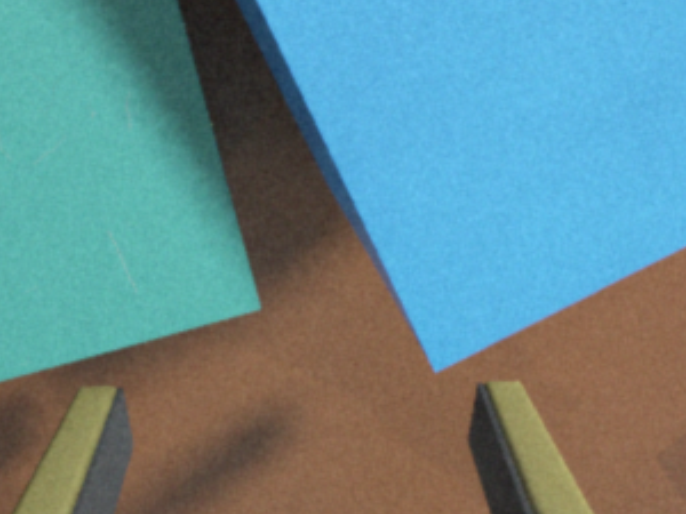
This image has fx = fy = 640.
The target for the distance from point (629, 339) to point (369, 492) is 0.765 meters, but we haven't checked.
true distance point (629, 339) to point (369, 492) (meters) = 0.09
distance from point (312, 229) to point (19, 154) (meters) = 0.078
